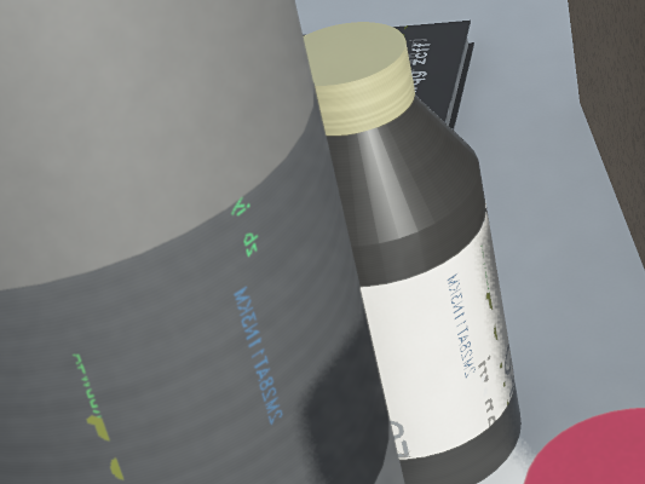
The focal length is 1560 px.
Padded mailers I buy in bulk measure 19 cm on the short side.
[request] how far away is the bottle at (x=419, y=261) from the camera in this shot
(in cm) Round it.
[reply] approximately 36 cm
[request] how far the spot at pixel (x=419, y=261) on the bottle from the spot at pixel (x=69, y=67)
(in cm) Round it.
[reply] approximately 16 cm
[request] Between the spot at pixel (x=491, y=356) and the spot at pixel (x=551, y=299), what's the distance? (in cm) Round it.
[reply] approximately 8 cm
